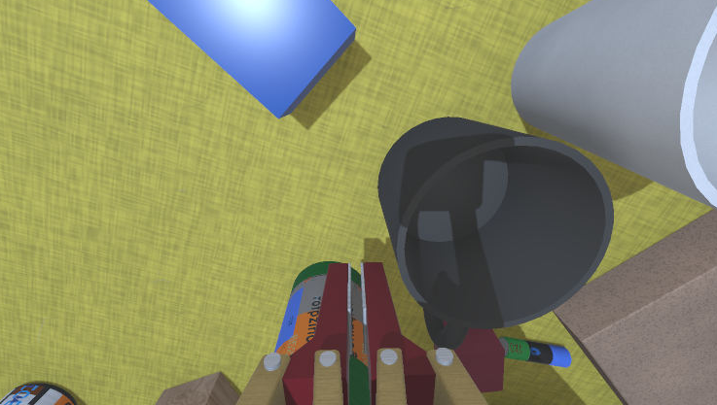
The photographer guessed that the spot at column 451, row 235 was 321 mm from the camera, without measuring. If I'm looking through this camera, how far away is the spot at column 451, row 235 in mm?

193 mm

